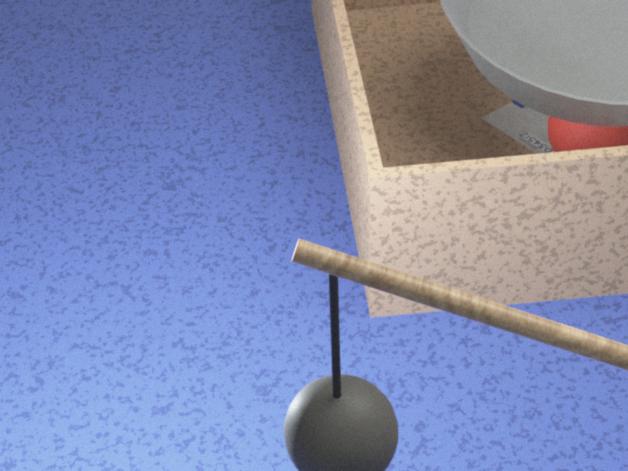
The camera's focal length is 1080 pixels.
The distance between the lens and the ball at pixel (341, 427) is 0.254 meters.
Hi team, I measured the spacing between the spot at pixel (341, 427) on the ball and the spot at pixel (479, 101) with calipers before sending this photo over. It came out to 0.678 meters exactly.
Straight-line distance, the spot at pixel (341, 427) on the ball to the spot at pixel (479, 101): 0.678 meters.
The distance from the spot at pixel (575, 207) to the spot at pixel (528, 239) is 0.036 meters.
